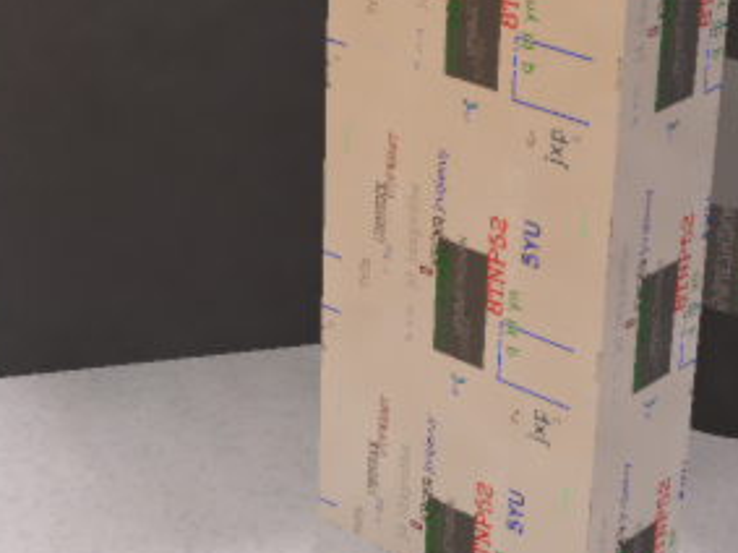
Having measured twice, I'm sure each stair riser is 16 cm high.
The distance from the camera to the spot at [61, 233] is 67 cm.
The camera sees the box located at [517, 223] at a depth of 54 cm.
